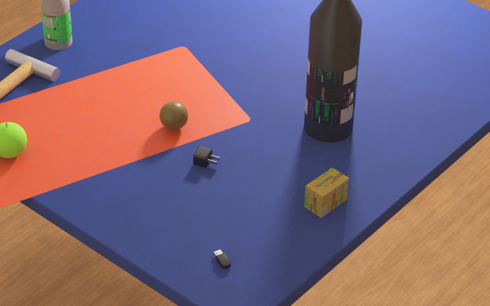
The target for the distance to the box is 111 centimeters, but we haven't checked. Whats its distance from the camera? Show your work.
True span ≈ 6.1 cm
Endpoints: (316, 178), (336, 206)
Apparent span = √((336 − 316)² + (206 − 178)²) = 34 px
Focal length ≈ 1350 px
Distance from the camera = focal length × true span / apparent span = 1350 × 6.1 / 34 = 242.2 cm
